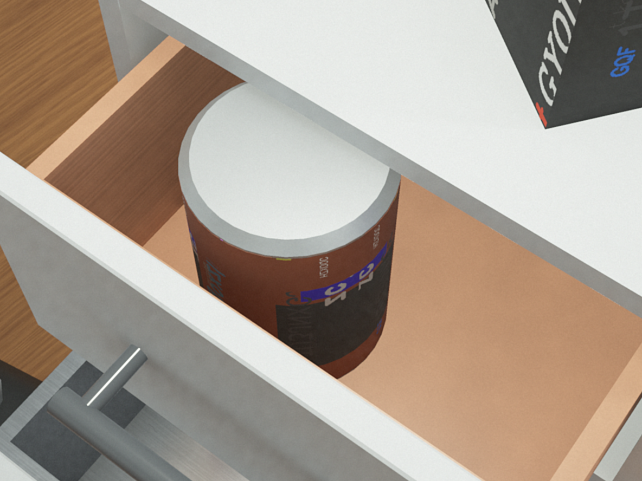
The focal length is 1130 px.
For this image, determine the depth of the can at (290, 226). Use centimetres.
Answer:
It's 35.4 centimeters away.
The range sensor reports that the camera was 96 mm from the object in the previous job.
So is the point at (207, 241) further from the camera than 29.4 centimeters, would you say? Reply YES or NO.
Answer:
YES.
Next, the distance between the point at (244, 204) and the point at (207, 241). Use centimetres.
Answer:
~2 centimeters
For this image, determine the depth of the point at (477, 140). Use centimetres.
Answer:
Roughly 35.5 centimeters from the viewpoint.
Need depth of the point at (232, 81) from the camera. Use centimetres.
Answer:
Close to 46.7 centimeters.
